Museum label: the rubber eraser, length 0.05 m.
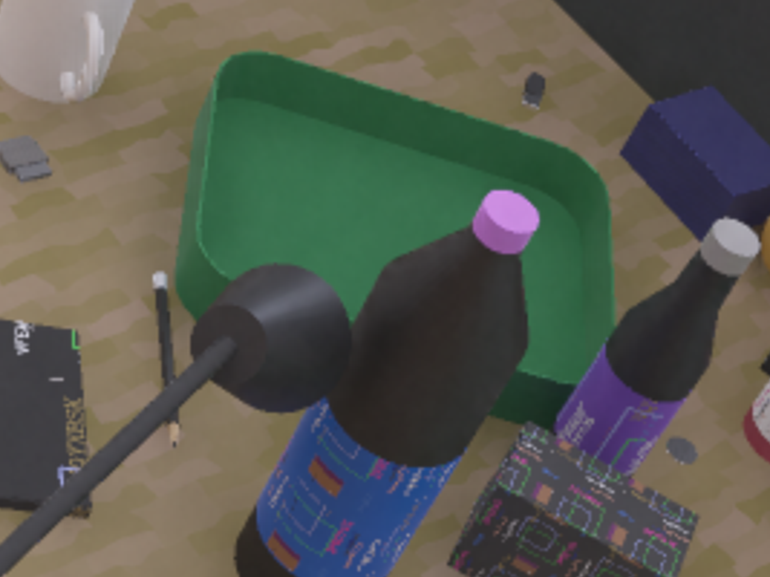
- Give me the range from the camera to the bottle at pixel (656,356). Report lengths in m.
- ~1.46 m.
